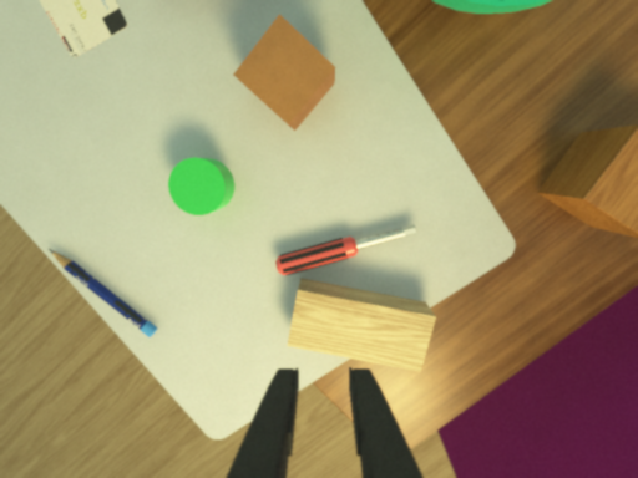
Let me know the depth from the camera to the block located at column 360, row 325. about 29.1 cm
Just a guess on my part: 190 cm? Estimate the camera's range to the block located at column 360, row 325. about 29.1 cm
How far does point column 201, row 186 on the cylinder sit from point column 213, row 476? about 120.6 cm
